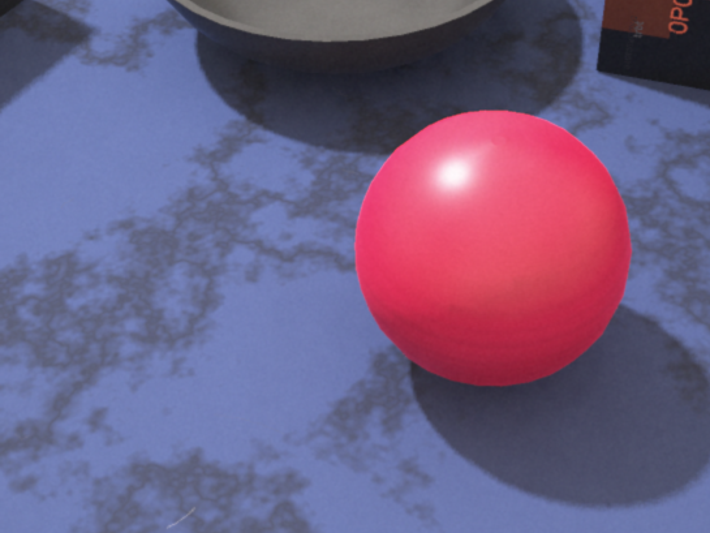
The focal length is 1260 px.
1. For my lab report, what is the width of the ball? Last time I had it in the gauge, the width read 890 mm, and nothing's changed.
Roughly 64 mm. The 890 mm figure must have the wrong number or unit.
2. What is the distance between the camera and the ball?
I'd say 273 mm.
